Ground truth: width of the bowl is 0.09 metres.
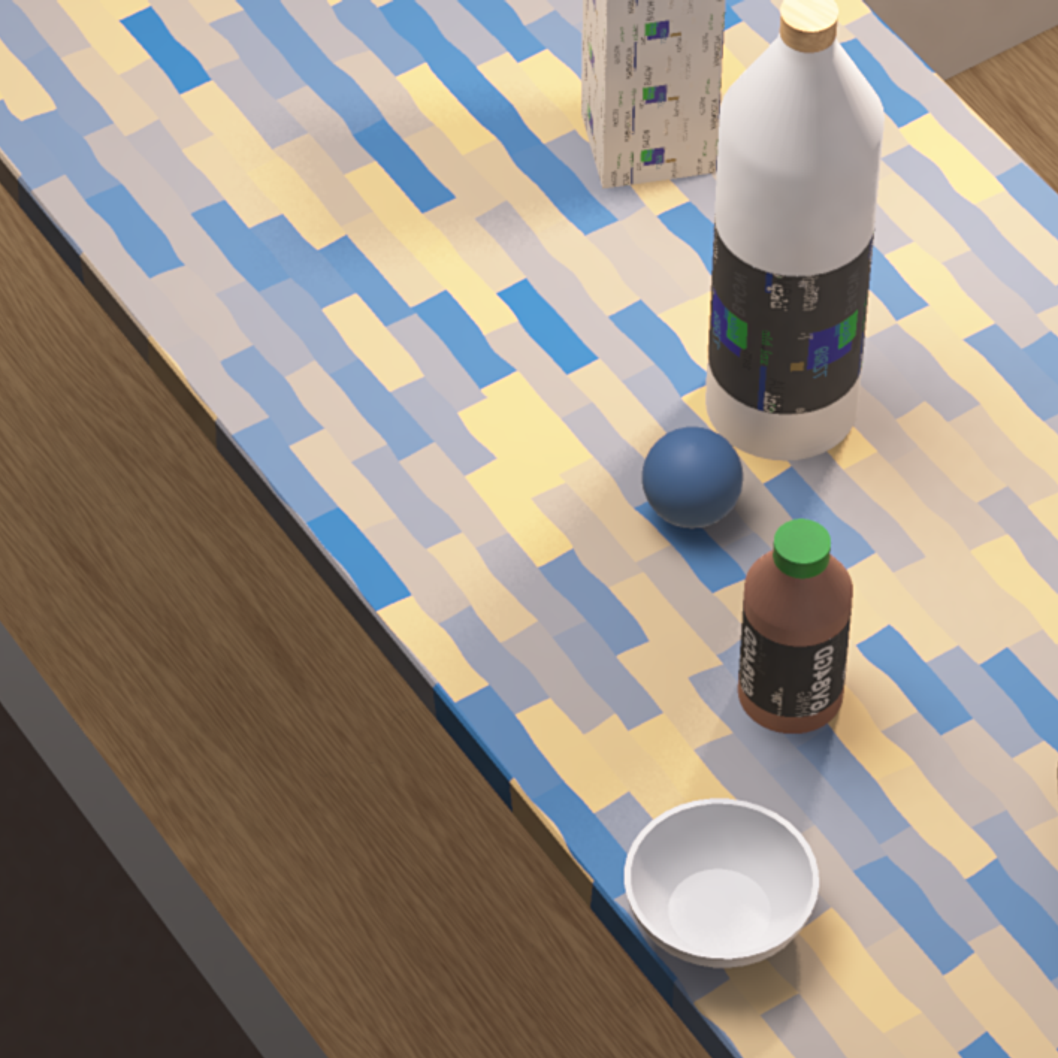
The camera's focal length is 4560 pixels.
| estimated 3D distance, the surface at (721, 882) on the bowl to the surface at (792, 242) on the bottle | 0.31 metres |
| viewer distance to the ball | 2.25 metres |
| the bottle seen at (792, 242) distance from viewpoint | 2.19 metres |
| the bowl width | 0.09 metres |
